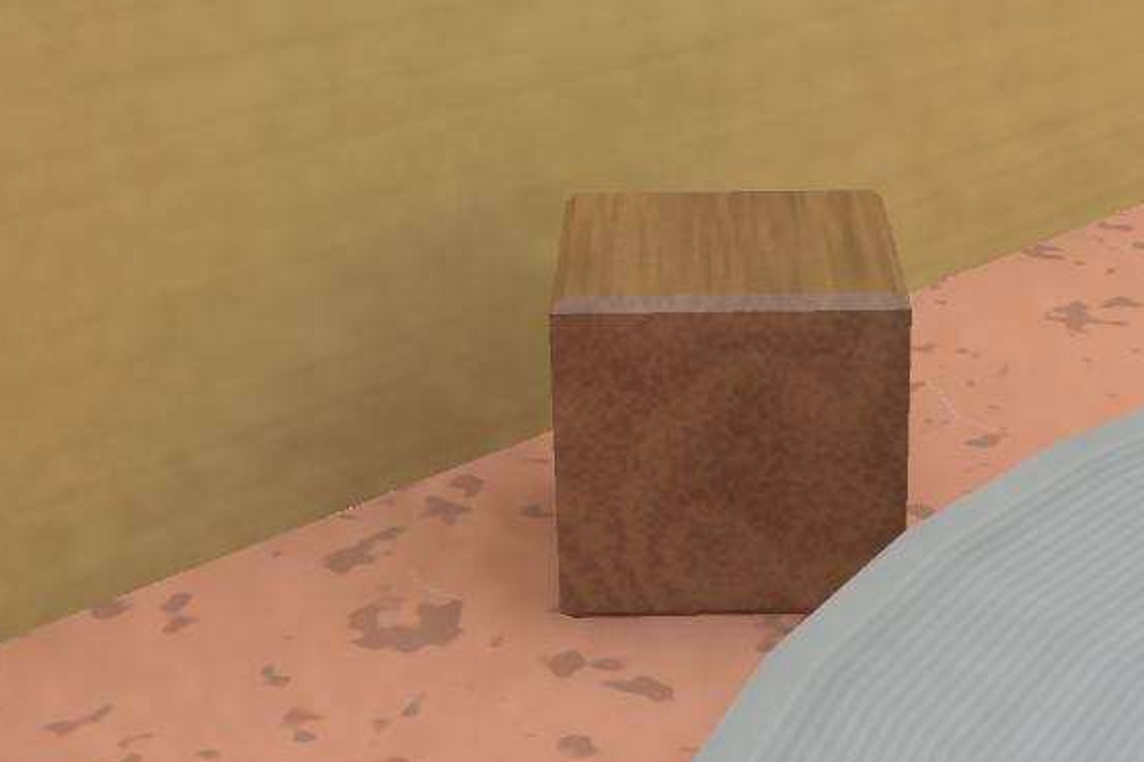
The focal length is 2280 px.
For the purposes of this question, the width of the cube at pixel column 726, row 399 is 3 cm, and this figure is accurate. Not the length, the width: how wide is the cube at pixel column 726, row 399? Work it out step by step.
Actual size = 3.0 cm (from the question)
There's nothing to calculate: the width is 3.0 cm.
